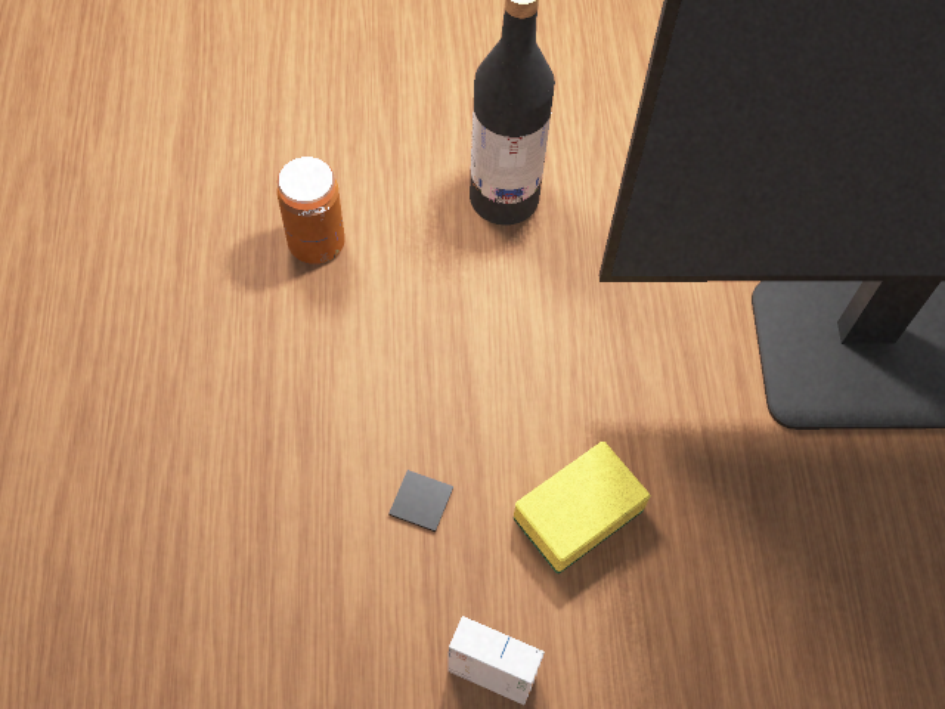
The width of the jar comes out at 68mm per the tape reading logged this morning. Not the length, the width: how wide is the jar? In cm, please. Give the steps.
Physical size ≈ 6.8 cm (as stated)
No estimate is needed, so the answer is 6.8 cm.
